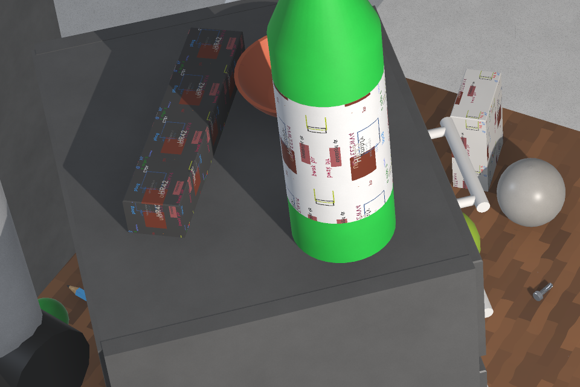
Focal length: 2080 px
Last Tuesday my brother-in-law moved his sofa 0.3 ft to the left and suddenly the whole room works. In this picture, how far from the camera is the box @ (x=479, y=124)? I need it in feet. 6.6
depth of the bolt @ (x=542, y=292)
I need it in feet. 6.4
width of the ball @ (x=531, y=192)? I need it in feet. 0.2
